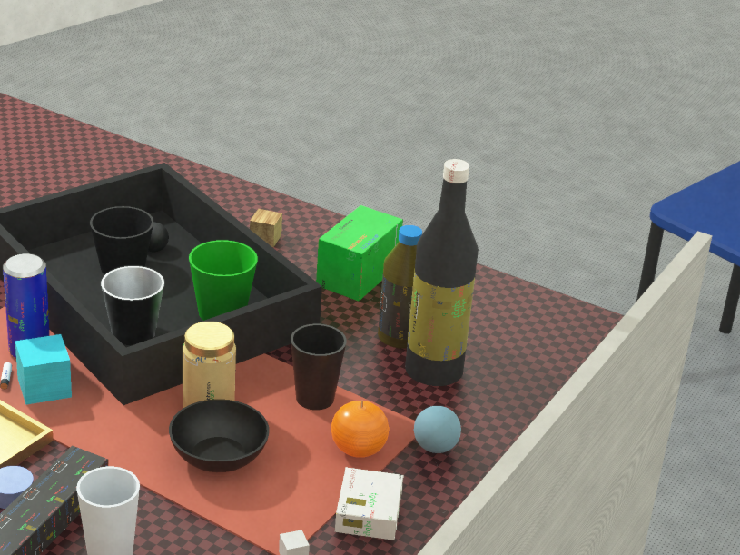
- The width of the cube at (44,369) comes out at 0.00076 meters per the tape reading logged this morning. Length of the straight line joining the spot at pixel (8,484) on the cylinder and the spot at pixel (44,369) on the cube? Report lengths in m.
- about 0.18 meters
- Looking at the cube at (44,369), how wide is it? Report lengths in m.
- 0.00076 meters can't be right. It looks like about 0.06 meters.
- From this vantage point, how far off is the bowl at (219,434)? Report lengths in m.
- about 1.83 meters
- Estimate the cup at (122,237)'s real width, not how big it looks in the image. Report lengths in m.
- about 0.08 meters
